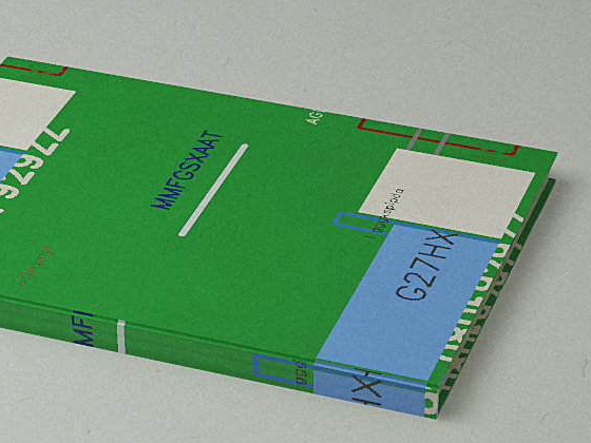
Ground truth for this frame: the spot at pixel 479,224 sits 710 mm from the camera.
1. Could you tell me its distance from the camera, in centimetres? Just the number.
71
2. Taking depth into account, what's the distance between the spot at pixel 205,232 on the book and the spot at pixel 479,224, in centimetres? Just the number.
7.7
